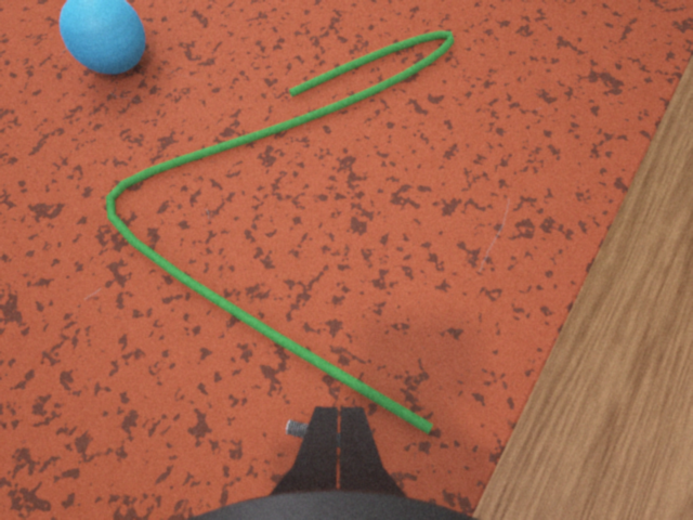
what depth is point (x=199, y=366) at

Point (x=199, y=366) sits about 273 mm away.

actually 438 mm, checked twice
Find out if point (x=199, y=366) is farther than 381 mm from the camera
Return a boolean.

True

